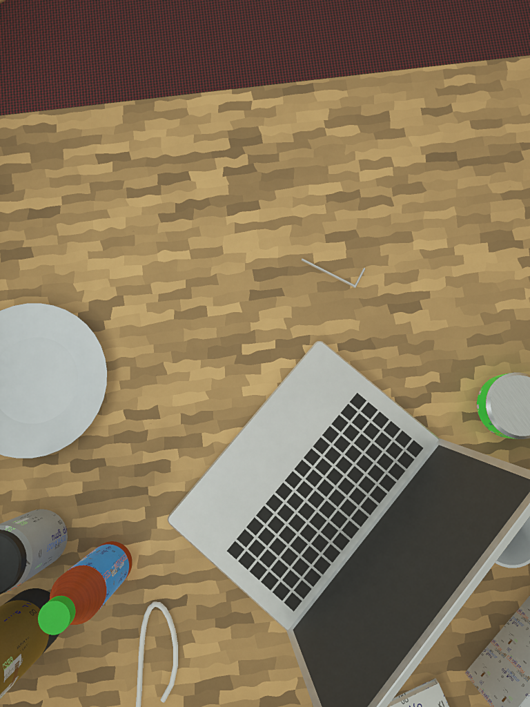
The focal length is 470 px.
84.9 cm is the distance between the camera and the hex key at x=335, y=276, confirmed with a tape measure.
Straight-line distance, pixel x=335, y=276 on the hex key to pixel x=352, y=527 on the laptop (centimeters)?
About 43.3 cm.
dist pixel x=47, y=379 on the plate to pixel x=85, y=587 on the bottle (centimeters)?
About 36.2 cm.
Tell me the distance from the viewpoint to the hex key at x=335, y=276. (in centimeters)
84.9 cm.
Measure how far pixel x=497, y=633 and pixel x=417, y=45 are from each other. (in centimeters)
About 219.2 cm.
